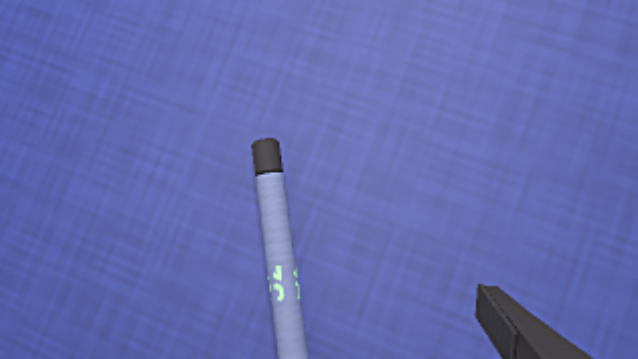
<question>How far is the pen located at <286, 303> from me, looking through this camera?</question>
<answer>25.9 cm</answer>
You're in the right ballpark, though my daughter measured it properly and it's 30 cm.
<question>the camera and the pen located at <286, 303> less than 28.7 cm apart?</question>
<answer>No</answer>
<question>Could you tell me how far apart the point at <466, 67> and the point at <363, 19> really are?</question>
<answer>4.5 cm</answer>
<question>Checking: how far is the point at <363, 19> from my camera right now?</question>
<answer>32.6 cm</answer>
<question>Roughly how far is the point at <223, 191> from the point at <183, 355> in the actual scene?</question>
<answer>6.6 cm</answer>
